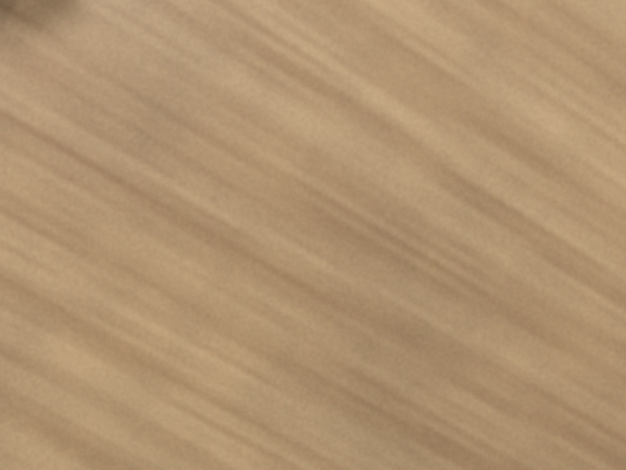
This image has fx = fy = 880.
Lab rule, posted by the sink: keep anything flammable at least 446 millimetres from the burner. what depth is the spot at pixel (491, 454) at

223 millimetres

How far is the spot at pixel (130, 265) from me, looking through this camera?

200 millimetres

